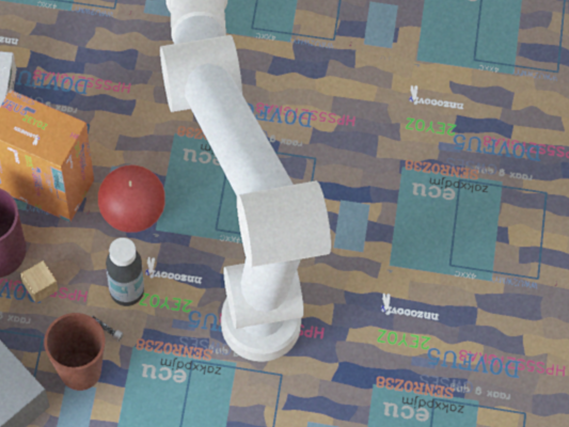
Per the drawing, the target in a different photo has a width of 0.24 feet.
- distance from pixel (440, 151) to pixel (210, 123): 1.6 feet.
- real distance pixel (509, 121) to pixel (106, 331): 1.9 feet.
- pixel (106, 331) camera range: 7.1 feet.
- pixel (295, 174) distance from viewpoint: 7.5 feet.
